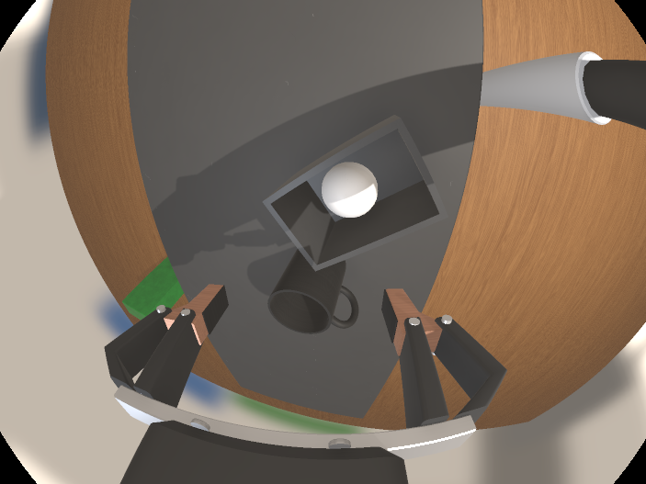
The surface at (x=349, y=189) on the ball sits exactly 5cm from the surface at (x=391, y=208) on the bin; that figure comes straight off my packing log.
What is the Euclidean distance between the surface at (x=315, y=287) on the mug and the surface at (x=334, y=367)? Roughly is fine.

37cm

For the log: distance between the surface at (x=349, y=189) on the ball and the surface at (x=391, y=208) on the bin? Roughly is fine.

5cm

